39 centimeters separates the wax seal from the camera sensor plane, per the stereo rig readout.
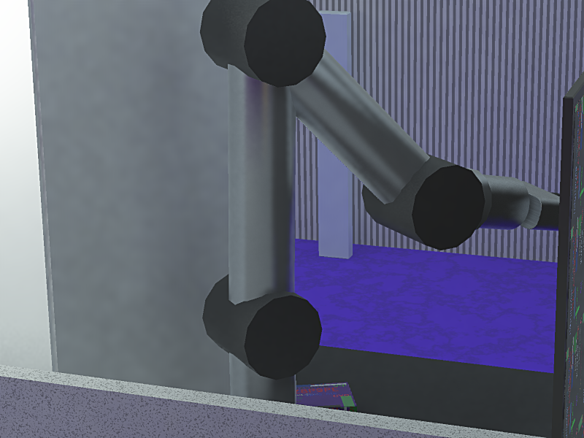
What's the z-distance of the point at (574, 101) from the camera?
116.1 centimeters
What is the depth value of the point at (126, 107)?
152.7 centimeters
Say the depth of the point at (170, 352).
166.5 centimeters
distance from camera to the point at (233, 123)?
152.1 centimeters
